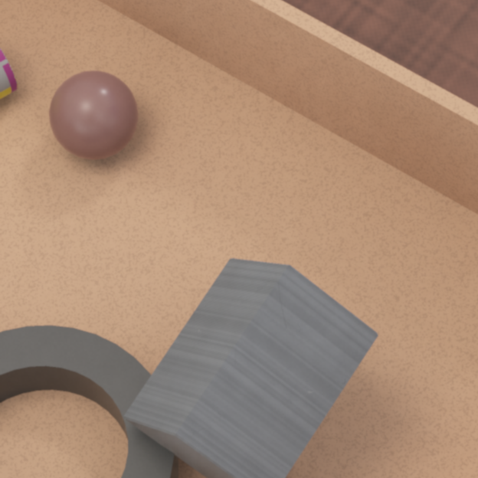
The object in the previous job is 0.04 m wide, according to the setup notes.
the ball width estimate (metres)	0.04
